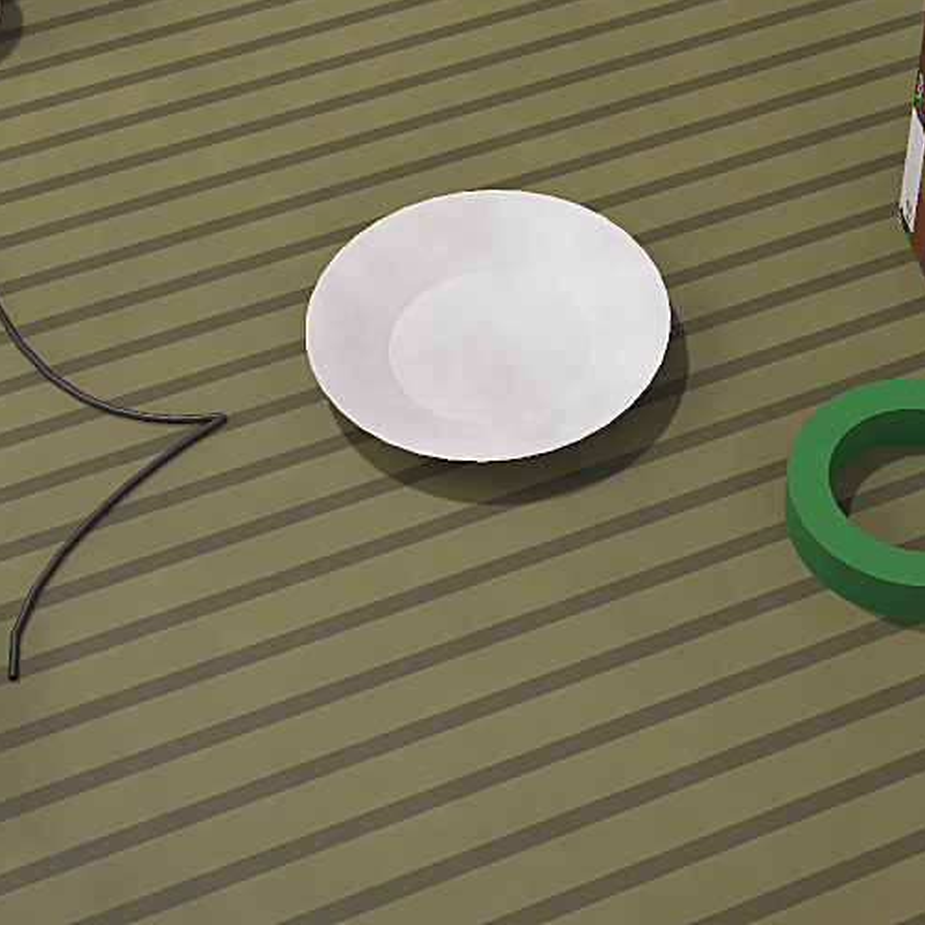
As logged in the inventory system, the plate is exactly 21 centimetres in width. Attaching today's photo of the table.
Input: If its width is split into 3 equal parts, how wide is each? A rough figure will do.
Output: That comes to 7 centimetres.
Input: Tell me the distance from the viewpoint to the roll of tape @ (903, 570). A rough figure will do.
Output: The camera is 108 centimetres from the roll of tape @ (903, 570).
